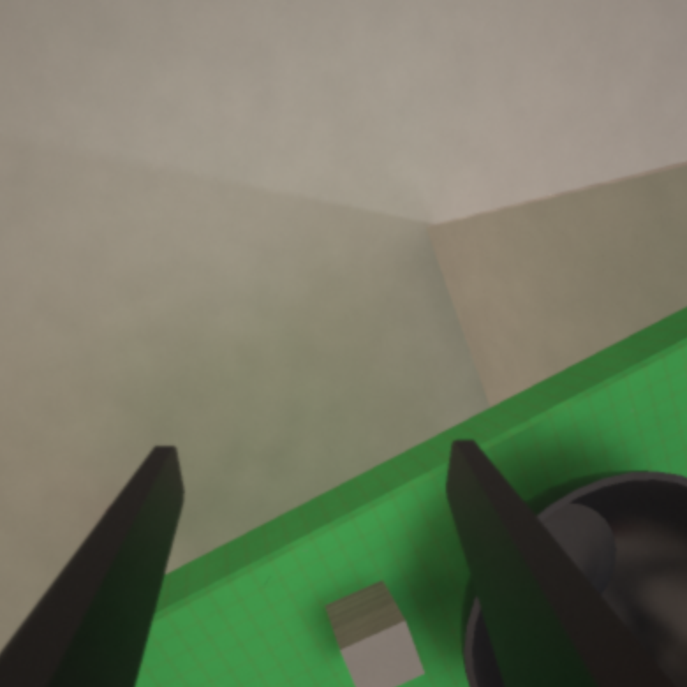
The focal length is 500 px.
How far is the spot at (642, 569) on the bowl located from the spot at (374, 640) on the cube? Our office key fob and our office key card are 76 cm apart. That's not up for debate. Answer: 13 cm
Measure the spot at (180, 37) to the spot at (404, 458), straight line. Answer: 102.1 cm
